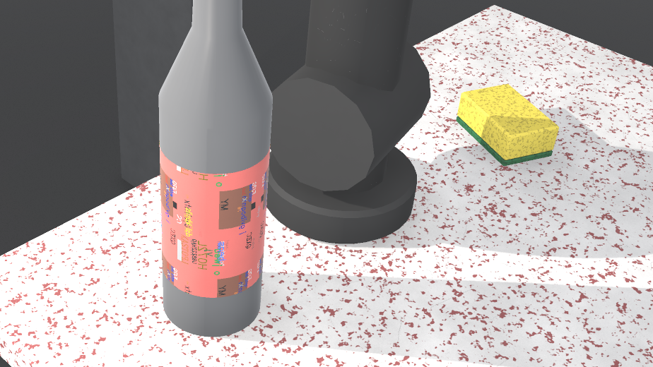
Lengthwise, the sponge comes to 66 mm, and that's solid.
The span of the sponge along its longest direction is 66 mm.
